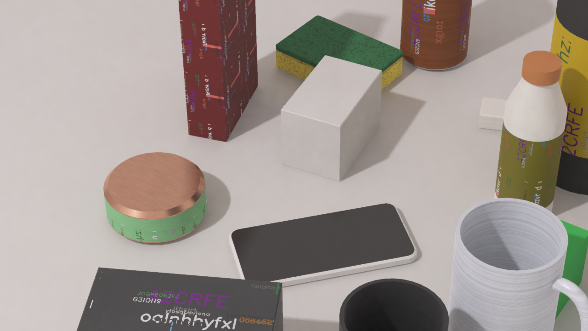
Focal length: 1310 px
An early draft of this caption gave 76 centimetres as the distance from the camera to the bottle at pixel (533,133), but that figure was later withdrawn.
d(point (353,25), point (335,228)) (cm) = 32
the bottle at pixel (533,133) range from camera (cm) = 104
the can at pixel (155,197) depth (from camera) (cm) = 108
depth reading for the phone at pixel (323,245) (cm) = 107
